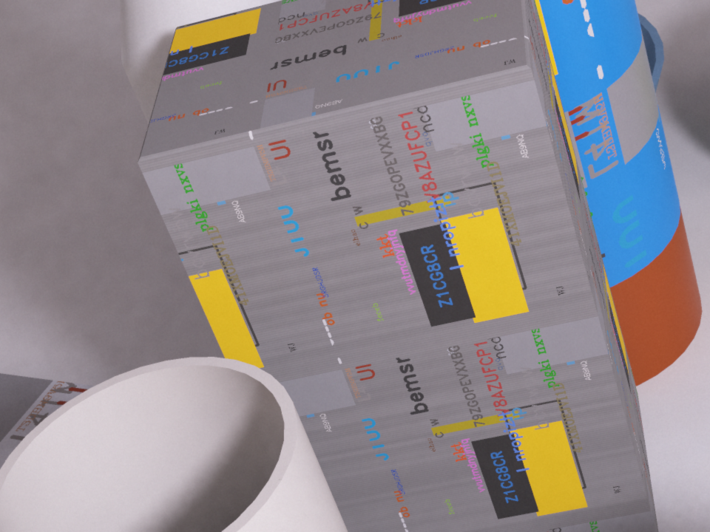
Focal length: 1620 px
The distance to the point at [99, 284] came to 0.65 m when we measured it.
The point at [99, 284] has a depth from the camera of 0.65 m.
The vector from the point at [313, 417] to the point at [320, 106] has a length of 0.09 m.
